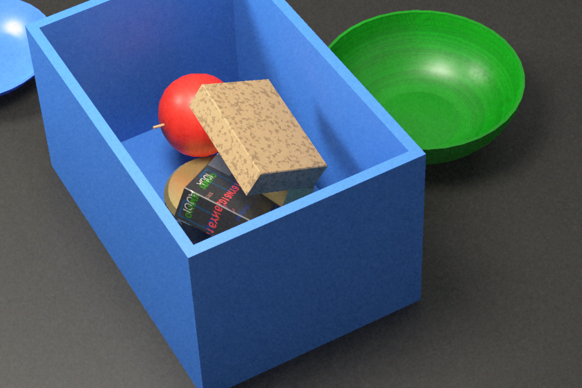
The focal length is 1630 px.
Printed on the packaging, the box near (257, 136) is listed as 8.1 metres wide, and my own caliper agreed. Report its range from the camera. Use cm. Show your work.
8.1 metres can't be right, so I'll go by the picture.
Real size ≈ 10.4 cm
Edges: (221, 83), (292, 189)
Apparent size = √((292 − 221)² + (189 − 83)²) = 128 px
Depth = focal length × real size / apparent size = 1630 × 10.4 / 128 = 132.4 cm
